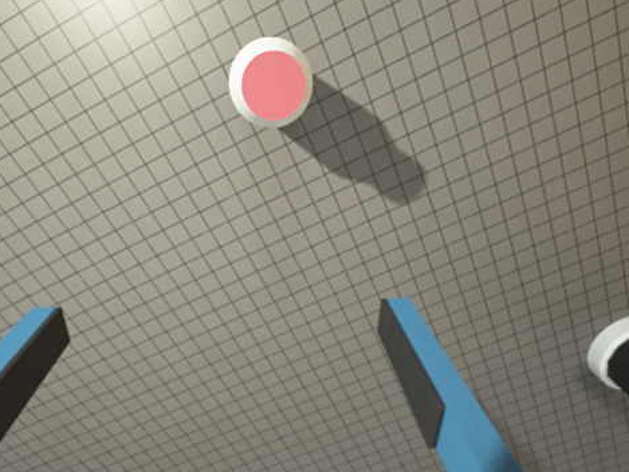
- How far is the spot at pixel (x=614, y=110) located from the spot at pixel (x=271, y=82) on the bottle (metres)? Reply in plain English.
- As the crow flies, the spot at pixel (x=271, y=82) on the bottle to the spot at pixel (x=614, y=110) is 0.339 m.
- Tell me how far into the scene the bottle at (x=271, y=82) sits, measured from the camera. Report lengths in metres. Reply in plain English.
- Relative to the camera, the bottle at (x=271, y=82) sits at a depth of 0.183 m.
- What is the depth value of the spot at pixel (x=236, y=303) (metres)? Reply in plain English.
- The scene depth at the spot at pixel (x=236, y=303) is 0.398 m.
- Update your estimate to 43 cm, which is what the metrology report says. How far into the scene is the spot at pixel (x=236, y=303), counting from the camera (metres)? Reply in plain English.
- The spot at pixel (x=236, y=303) has a depth from the camera of 0.43 m.
